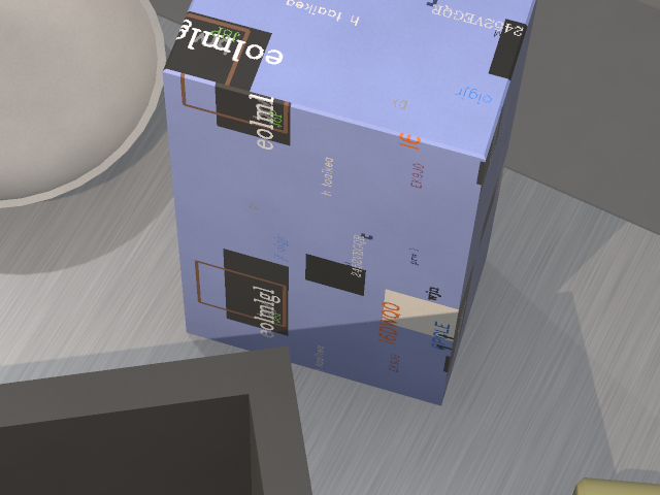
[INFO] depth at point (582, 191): 1562 mm
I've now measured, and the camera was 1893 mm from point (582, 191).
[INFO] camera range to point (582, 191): 1893 mm
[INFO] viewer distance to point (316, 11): 658 mm
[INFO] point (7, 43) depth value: 880 mm
